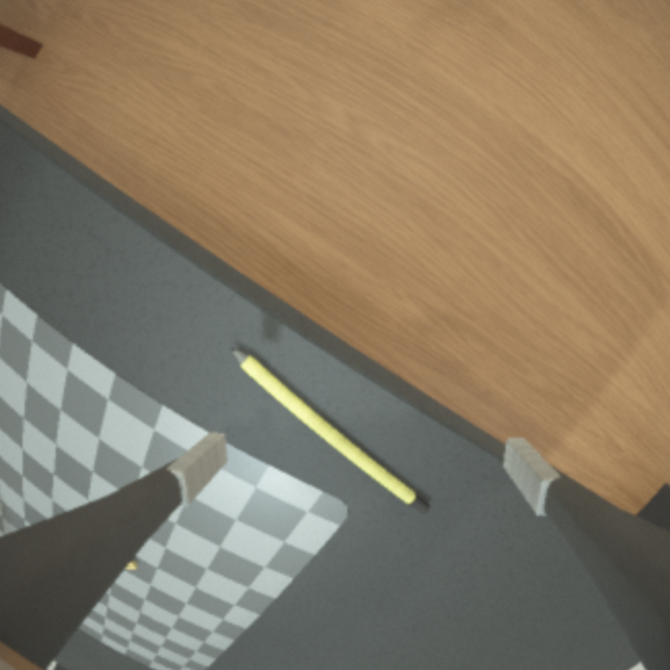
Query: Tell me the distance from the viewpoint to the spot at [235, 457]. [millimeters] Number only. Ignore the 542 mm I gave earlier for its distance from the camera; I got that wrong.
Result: 208
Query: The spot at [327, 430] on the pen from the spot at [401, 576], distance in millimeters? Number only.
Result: 137
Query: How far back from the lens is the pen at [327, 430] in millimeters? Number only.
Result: 192
